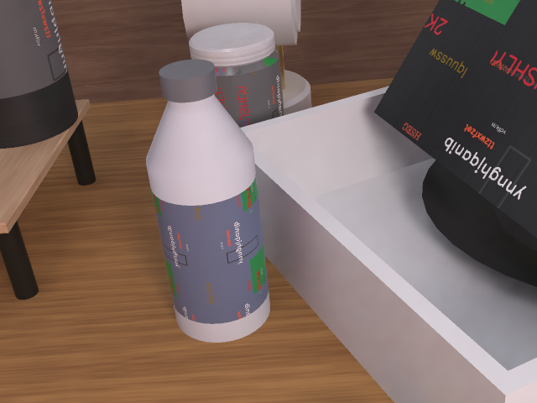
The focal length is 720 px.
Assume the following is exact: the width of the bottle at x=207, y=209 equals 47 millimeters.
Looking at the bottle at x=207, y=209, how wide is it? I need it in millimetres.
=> You said it's 47 millimeters.
